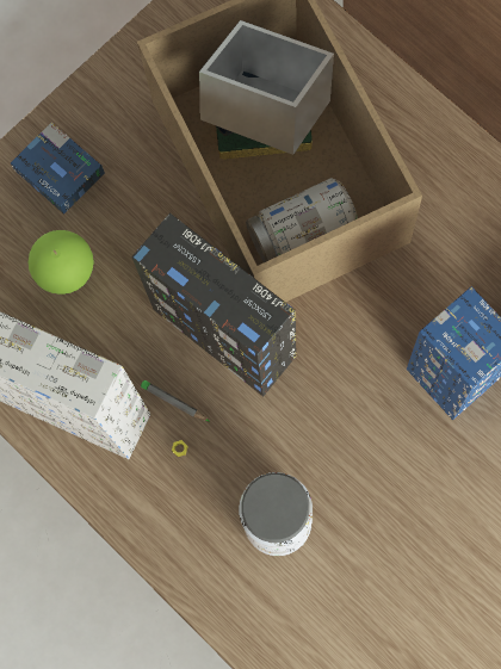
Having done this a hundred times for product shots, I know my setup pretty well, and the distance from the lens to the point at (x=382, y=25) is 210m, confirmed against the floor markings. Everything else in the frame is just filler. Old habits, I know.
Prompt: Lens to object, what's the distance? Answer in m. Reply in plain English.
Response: I think there's been a mix-up: it looks like 2.3m, not 210m.

